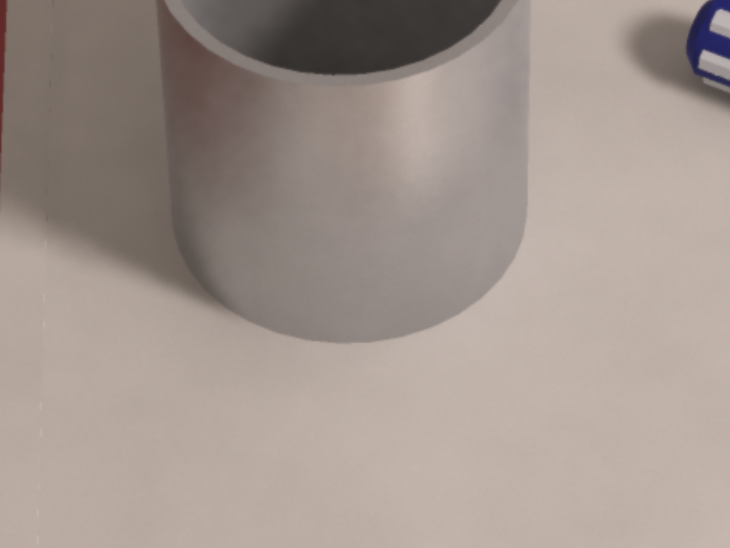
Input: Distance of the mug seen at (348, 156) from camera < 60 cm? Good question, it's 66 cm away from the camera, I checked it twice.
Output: No.
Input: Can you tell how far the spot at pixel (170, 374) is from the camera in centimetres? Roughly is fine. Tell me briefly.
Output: The spot at pixel (170, 374) is at a depth of 69 cm.
